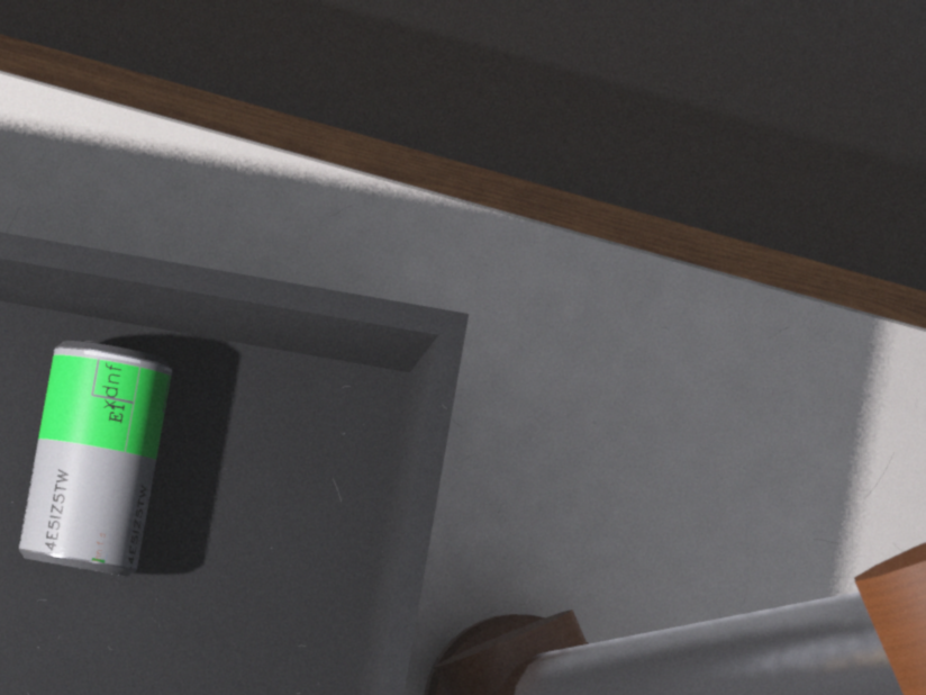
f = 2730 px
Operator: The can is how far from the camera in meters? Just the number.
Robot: 1.48
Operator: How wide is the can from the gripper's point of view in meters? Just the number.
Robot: 0.07
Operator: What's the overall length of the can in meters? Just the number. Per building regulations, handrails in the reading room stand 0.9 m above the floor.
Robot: 0.12
